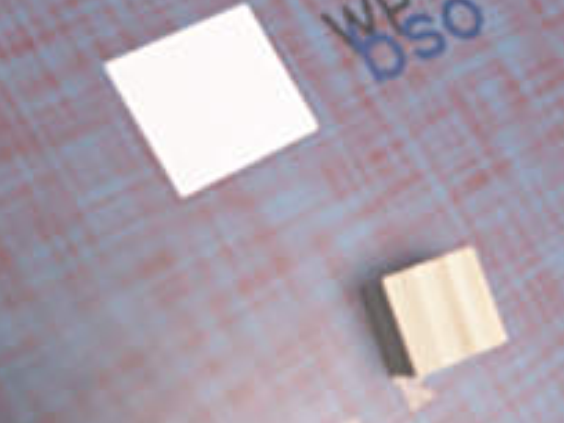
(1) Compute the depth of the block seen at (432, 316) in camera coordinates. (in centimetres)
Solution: 19.2 centimetres.
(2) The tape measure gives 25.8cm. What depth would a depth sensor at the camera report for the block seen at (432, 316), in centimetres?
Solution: 25.8 centimetres.
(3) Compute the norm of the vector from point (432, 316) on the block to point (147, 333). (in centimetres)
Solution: 8.4 centimetres.
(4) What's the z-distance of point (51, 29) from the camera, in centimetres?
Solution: 28.6 centimetres.
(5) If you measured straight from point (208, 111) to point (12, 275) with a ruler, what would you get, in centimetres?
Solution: 7.4 centimetres.
